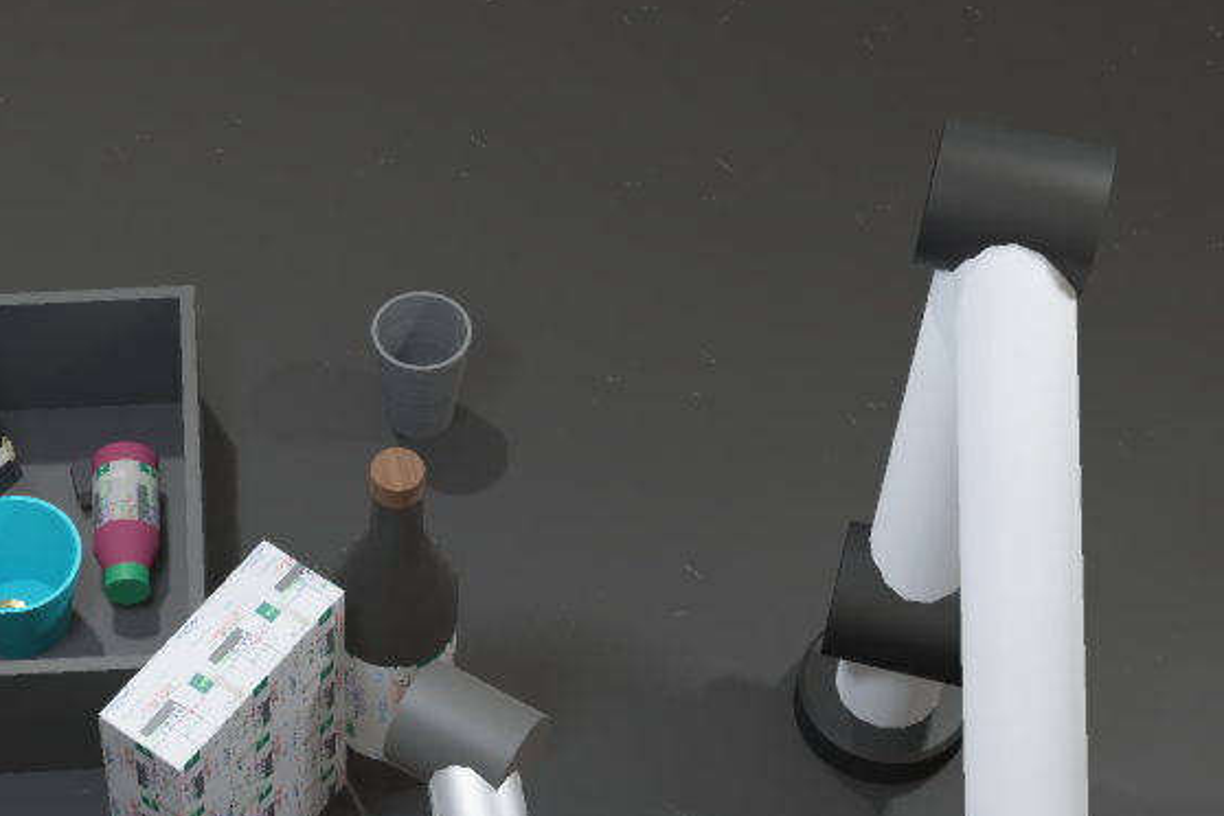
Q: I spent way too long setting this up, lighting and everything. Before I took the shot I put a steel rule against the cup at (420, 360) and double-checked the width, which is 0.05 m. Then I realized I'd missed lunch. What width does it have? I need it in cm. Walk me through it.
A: True size: about 5.0 cm (your figure)
Answer: 5.0 cm
